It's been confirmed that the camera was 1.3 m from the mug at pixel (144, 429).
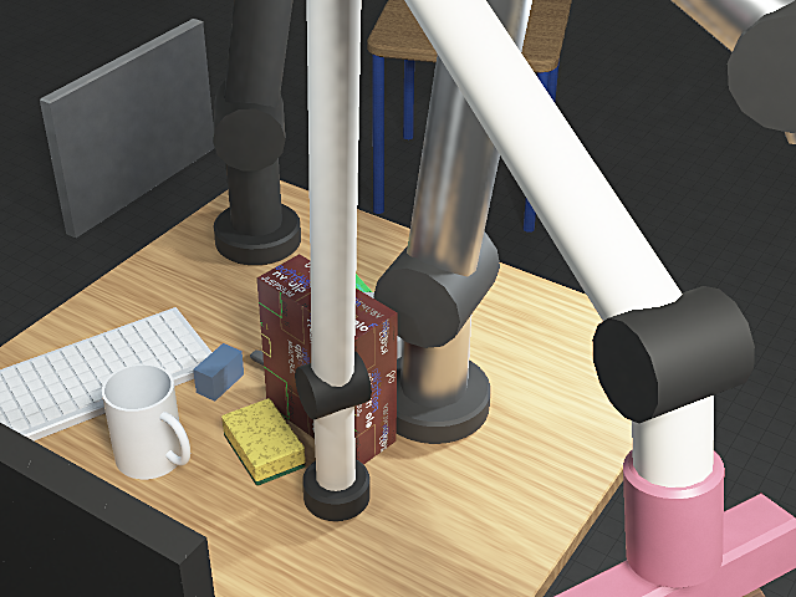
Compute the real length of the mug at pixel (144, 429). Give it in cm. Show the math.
Distance from the camera ≈ 130.0 cm, as given
Edge pixels: (130, 366), (158, 477)
Apparent size = √((158 − 130)² + (477 − 366)²) = 114 px
Focal length ≈ 1170 px
Actual size = distance from the camera × apparent size / focal length = 130.0 × 114 / 1170 = 12.7 cm
